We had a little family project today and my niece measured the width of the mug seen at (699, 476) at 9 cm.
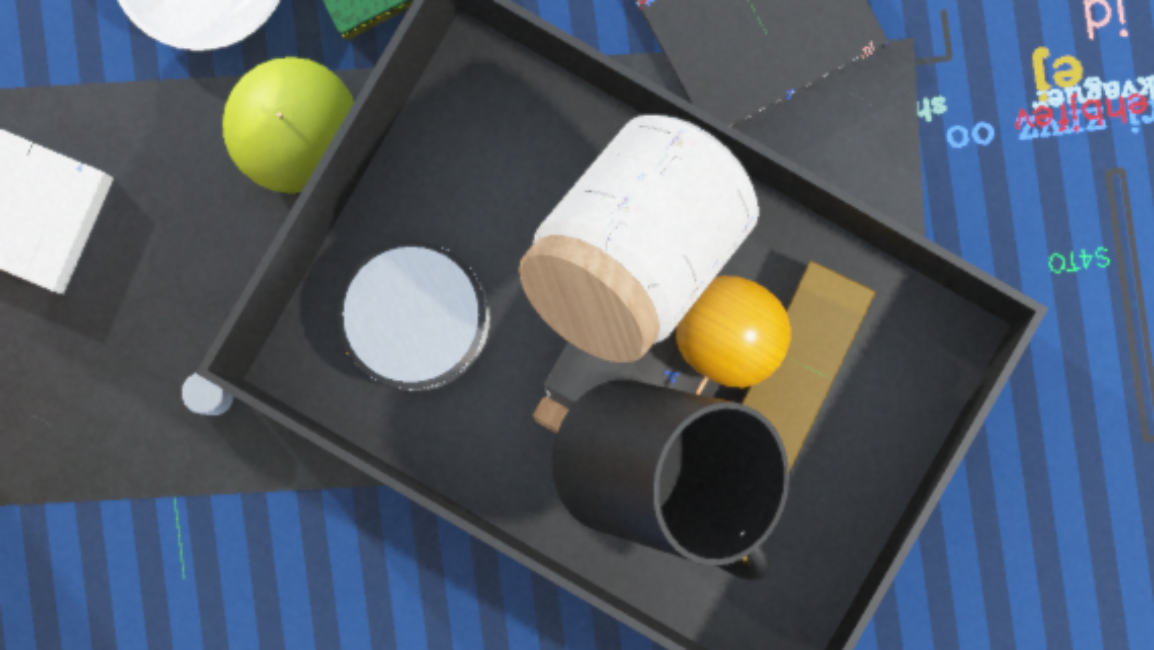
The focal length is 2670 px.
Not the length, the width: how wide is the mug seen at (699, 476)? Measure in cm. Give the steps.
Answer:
Physical size = 9.0 cm (given)
There's nothing to calculate: the width is 9.0 cm.
